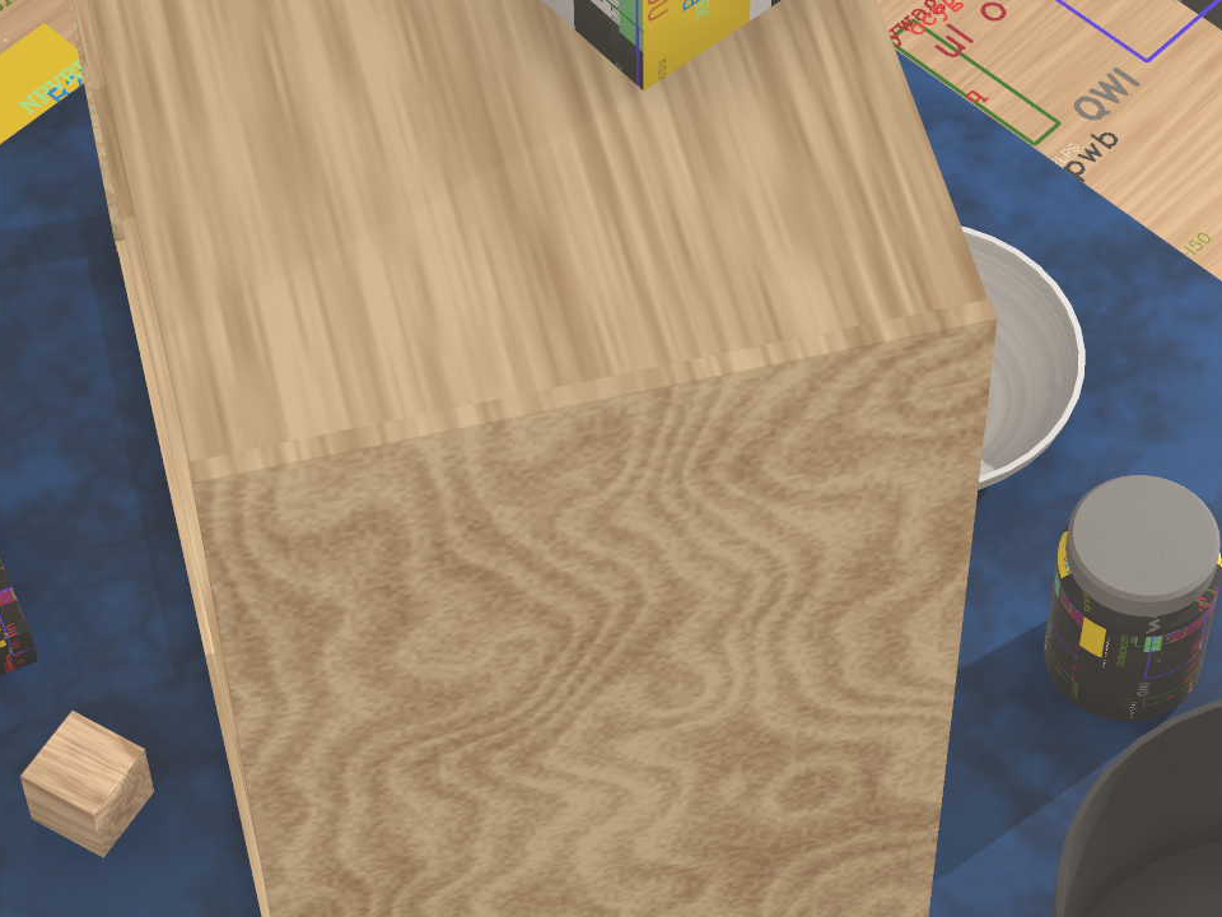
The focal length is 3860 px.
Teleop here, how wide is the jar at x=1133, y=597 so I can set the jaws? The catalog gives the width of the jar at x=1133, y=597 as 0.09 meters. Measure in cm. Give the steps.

Real size: about 9.0 cm (given)
So the width is 9.0 cm.
